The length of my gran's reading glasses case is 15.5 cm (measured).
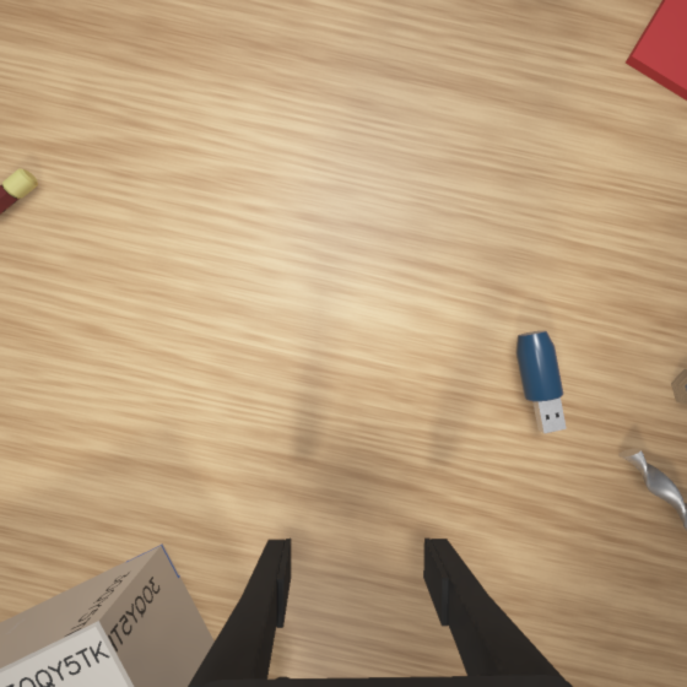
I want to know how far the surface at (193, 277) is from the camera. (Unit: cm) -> I'd estimate 15.4 cm.
